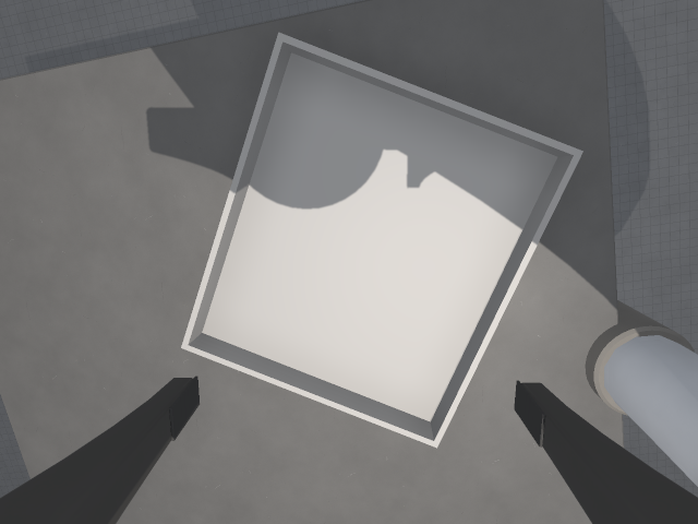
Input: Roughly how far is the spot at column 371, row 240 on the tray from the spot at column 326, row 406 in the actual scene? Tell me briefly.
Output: Around 7.1in, point to point.
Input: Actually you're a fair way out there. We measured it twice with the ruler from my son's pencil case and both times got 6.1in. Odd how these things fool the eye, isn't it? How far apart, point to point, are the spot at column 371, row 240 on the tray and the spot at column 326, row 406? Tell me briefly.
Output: Based on your figure, 6.1in.
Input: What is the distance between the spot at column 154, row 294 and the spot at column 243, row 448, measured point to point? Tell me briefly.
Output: I get 6.4in.
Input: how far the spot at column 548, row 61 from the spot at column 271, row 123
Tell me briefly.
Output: It comes to 8.2in.
